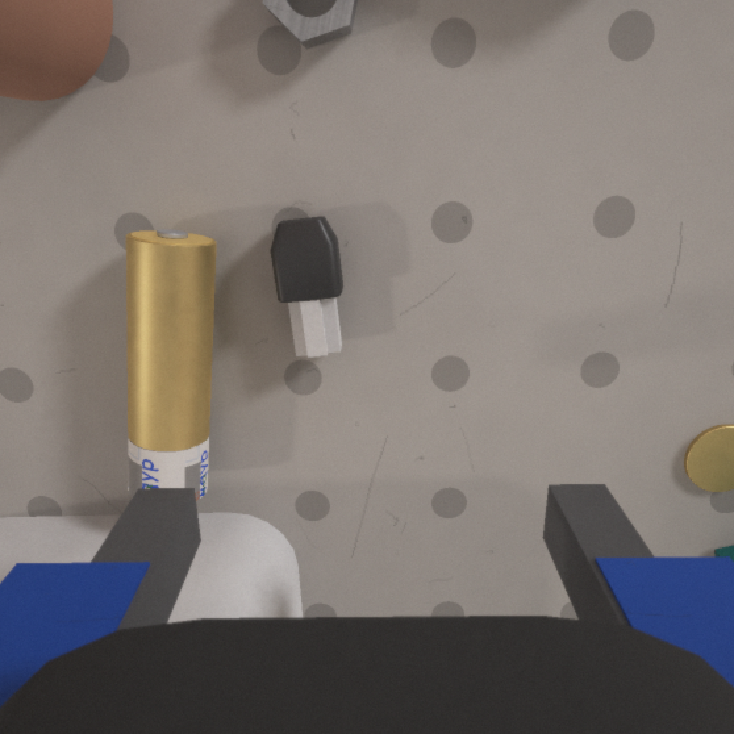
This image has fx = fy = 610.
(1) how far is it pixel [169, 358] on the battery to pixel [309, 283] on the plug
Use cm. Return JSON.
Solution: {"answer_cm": 3.9}
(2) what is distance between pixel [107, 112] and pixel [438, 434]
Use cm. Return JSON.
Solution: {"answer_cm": 12}
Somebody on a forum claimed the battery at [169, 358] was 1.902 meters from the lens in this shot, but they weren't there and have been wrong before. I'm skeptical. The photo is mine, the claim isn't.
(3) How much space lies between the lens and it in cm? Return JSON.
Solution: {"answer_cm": 14.7}
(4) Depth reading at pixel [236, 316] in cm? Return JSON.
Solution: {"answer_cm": 16.5}
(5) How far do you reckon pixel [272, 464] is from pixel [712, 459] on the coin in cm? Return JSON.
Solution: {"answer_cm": 12.6}
